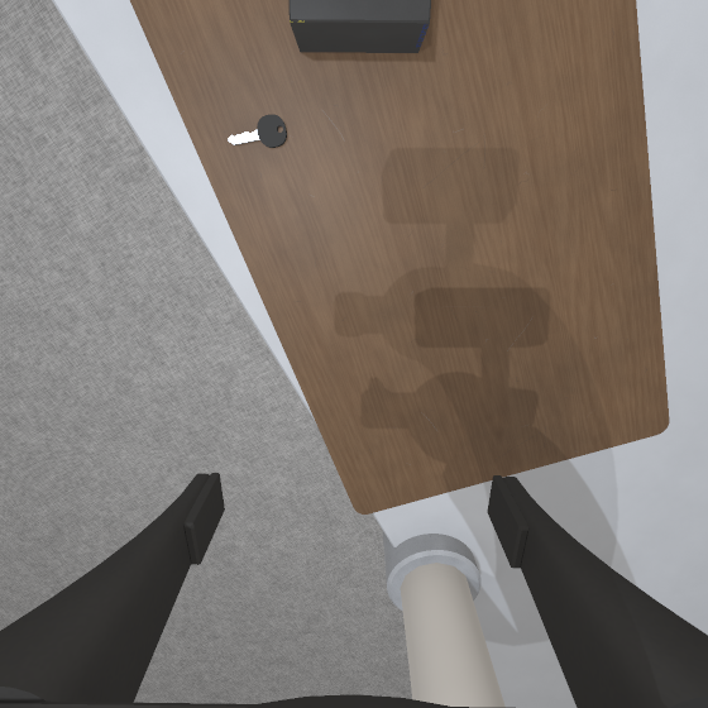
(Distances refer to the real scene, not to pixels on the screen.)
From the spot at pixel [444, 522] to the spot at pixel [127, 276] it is 96.8 centimetres.
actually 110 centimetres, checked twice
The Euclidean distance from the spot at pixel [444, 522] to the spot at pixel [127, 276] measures 110 centimetres.
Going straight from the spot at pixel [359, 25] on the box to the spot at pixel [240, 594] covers 181.8 centimetres.
